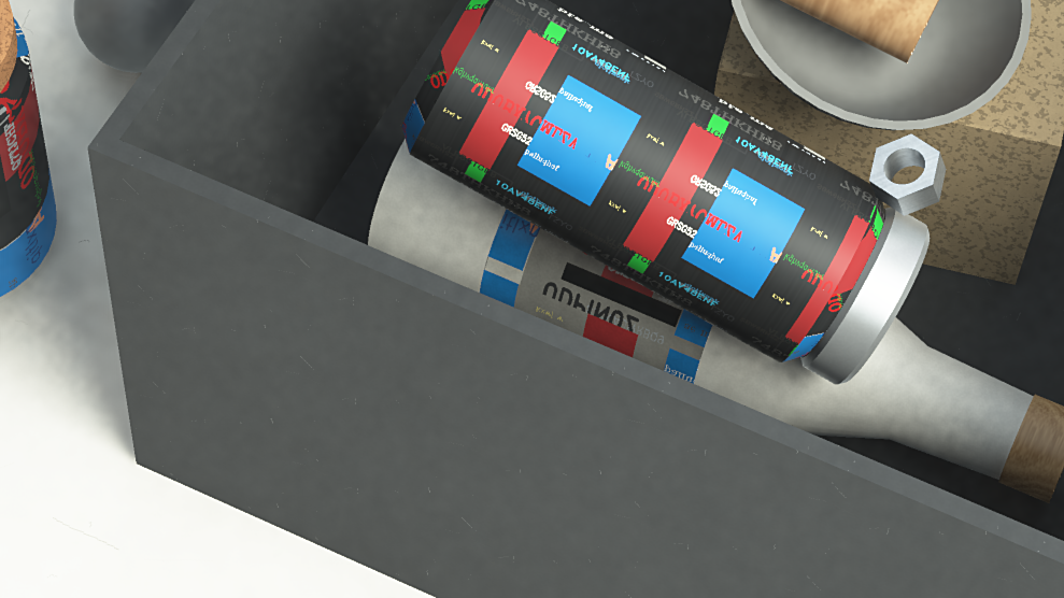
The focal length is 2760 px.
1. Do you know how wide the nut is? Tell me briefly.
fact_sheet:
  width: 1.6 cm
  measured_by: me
From what you told me, 1.6 cm.
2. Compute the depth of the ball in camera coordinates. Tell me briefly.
Depth: 68.1 cm.
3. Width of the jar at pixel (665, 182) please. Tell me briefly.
4.3 cm
